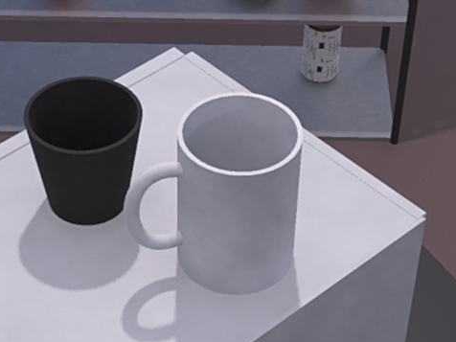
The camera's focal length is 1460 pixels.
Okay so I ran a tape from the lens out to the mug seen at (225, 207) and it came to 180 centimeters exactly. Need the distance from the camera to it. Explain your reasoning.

Distance from the camera = 180.0 cm (given)
Answer: 180.0 cm
